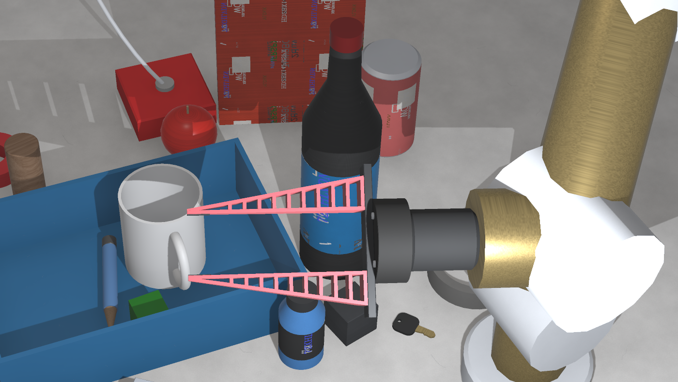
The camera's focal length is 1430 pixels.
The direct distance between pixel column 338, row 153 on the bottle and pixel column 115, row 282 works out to 27.4 cm.
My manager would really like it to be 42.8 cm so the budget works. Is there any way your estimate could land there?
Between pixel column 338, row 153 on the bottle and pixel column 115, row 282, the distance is 27.4 cm.
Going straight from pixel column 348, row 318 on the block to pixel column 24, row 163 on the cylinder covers 37.1 cm.
